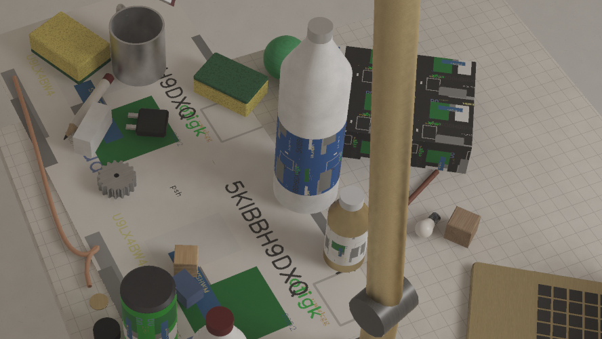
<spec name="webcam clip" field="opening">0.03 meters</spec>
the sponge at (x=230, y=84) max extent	0.1 meters
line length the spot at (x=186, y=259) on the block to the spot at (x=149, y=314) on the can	0.17 meters
